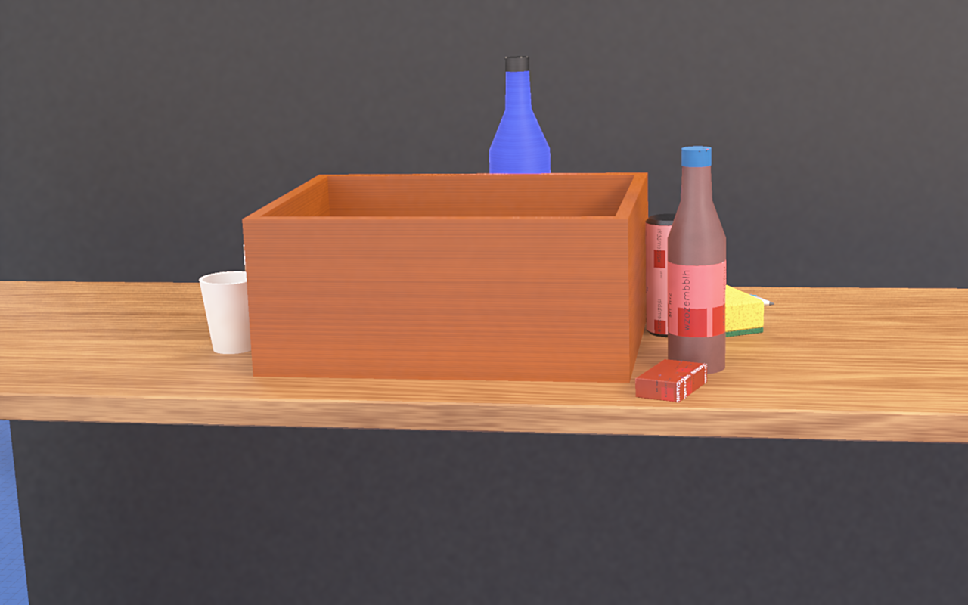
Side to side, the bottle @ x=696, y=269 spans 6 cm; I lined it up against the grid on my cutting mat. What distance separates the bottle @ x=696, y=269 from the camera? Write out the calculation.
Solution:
Physical size: about 6.0 cm (given)
Endpoints: (667, 260), (725, 260)
Apparent size = 725 - 667 = 58 px
Focal length: about 1560 px
Distance from the camera = focal length * physical size / apparent size = 1560 * 6.0 / 58 = 161.4 cm
